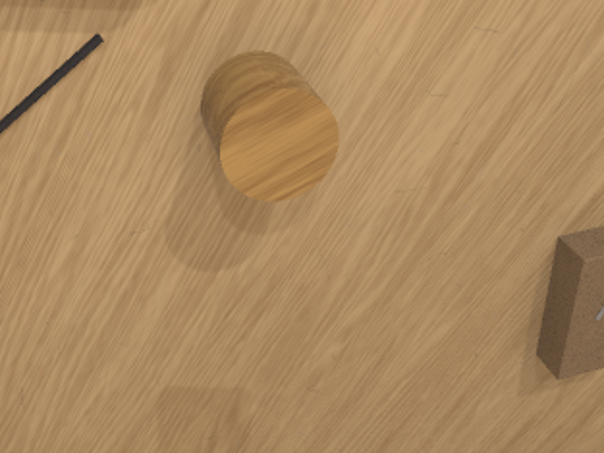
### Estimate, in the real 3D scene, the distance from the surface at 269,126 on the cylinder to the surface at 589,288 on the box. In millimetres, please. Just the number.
273

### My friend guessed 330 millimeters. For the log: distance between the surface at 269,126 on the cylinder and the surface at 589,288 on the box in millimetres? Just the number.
273

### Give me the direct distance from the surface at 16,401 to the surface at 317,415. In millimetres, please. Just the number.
208

